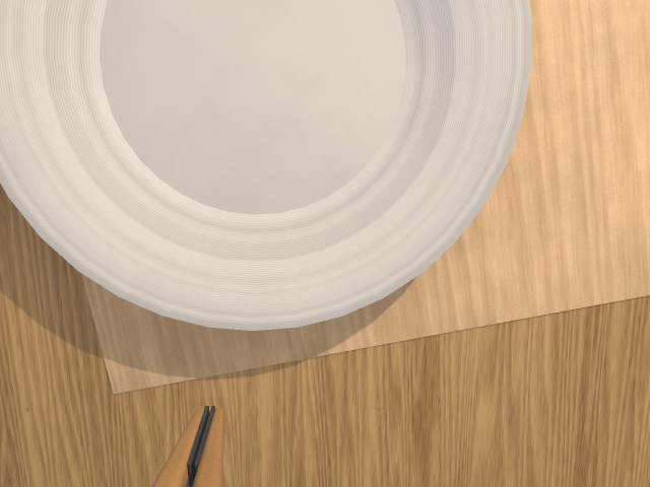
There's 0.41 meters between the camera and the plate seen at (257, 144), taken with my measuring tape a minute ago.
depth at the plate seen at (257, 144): 0.41 meters
